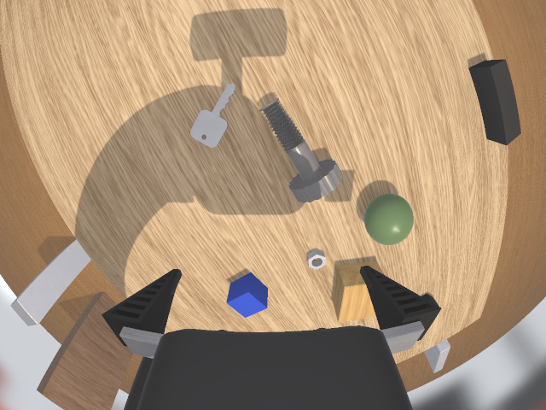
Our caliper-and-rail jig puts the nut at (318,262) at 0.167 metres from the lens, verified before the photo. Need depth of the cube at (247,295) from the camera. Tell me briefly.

0.156 metres from the camera.

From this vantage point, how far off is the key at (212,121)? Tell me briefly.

0.126 metres.

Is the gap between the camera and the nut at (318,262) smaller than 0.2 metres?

yes

